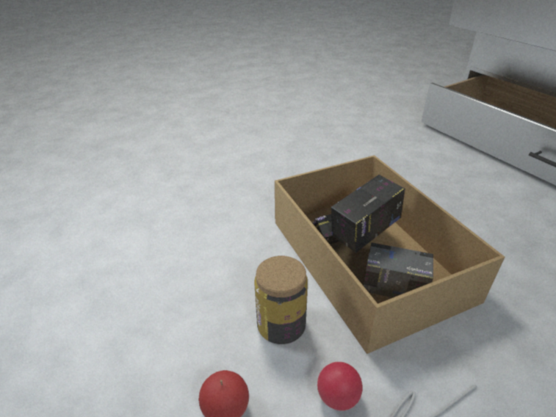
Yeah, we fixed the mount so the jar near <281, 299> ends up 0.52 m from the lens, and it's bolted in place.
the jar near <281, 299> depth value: 0.52 m.
